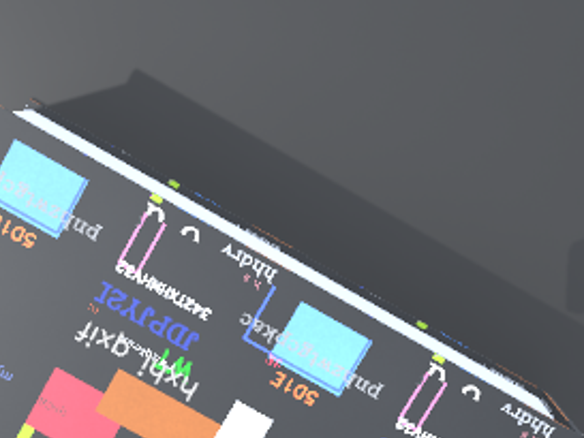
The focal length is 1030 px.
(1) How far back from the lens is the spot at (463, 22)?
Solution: Depth: 0.235 metres.
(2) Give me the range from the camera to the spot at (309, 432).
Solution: The depth is 0.215 metres.
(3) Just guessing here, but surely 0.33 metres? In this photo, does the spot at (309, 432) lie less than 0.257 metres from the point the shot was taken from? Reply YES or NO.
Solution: YES
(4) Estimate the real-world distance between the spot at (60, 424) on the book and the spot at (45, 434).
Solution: Approximately 0.004 metres.
